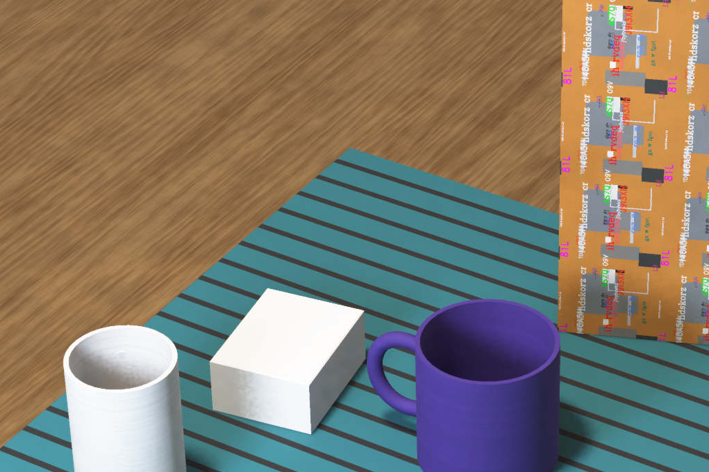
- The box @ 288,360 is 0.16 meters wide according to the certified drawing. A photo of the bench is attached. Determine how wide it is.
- 0.16 meters
